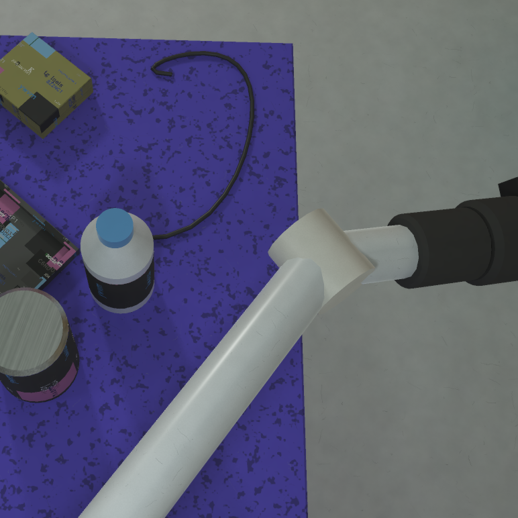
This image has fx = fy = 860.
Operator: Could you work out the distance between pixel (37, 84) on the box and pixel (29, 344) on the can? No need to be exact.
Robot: 30 cm
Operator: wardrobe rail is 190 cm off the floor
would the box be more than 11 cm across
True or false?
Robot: false
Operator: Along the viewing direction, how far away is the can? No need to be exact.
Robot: 68 cm
